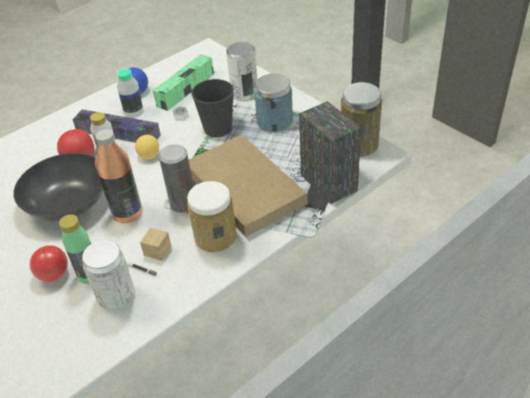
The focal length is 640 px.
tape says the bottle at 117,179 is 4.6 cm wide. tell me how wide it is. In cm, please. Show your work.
Physical size = 4.6 cm, as given
Answer: 4.6 cm
